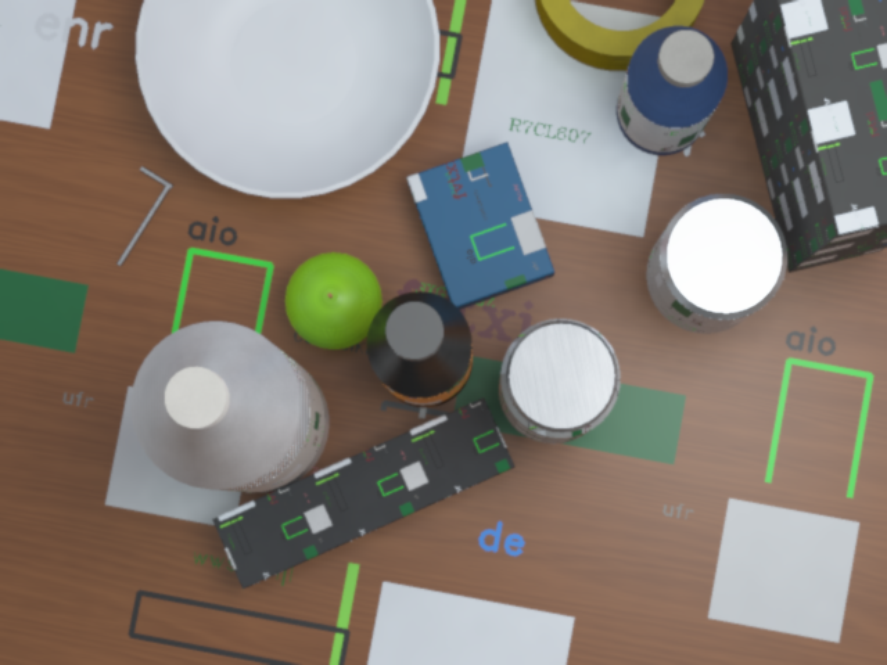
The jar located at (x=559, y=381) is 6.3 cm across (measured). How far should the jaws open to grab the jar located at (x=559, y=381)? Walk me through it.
Real span = 6.3 cm, as given
There's nothing to calculate: the width is 6.3 cm.
